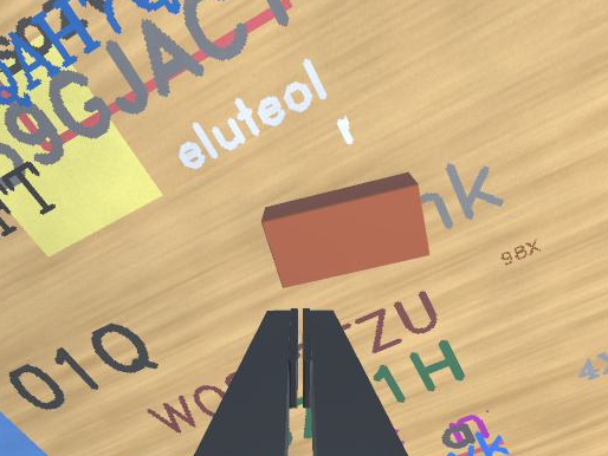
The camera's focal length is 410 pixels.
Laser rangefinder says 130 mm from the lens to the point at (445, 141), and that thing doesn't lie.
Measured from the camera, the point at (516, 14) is 116 mm away.
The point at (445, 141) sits 130 mm from the camera.
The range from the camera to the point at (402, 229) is 127 mm.
